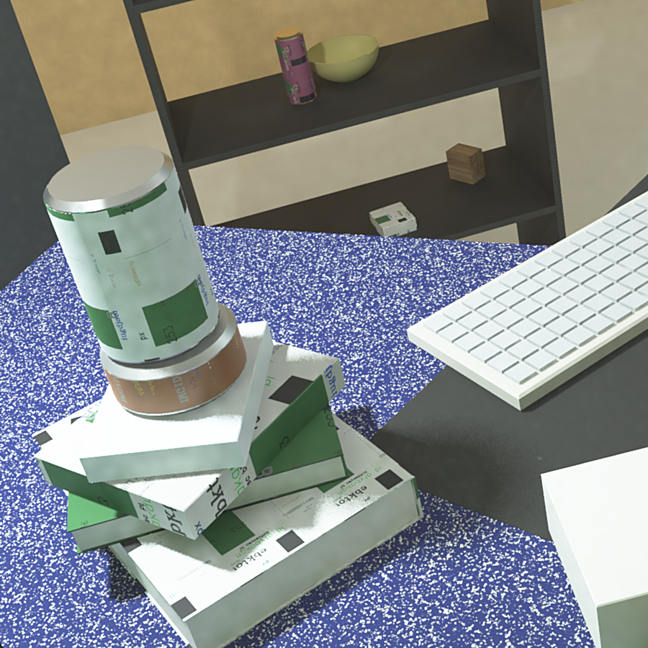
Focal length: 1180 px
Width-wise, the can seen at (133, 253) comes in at 72 mm.
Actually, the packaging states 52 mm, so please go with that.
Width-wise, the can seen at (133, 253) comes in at 52 mm.
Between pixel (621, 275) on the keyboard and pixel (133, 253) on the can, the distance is 293 mm.
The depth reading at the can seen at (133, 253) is 475 mm.
